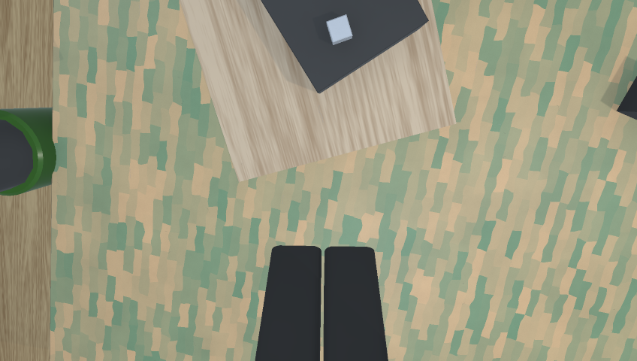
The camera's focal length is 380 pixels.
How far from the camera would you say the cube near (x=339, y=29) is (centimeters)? 30.4cm
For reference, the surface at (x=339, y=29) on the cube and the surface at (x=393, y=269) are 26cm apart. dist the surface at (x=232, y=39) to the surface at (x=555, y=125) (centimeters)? 33.8cm
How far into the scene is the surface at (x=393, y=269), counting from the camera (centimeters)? 42.3cm
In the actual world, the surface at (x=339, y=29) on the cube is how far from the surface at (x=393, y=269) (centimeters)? 26cm
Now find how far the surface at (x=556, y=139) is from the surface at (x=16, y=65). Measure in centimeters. 127.9cm
